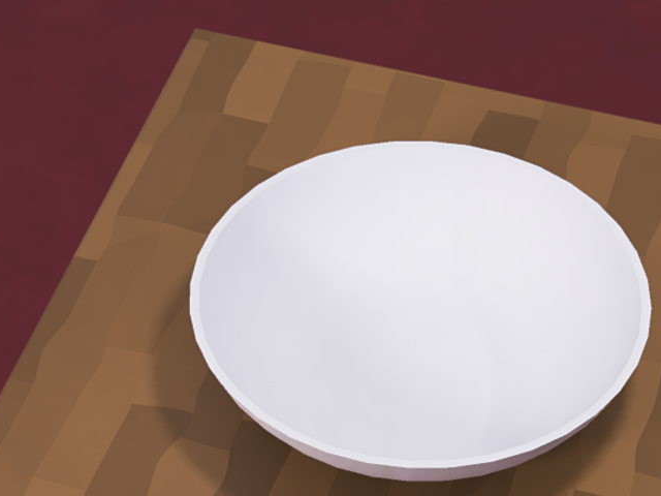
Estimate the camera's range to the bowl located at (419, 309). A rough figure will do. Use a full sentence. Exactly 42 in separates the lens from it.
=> Along the camera's viewing axis, the bowl located at (419, 309) is 42 in out.
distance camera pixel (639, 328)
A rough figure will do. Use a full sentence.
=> The z-distance from the camera to pixel (639, 328) is 40 in.
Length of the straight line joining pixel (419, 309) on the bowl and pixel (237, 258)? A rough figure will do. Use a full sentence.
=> Pixel (419, 309) on the bowl and pixel (237, 258) are 3 in apart.
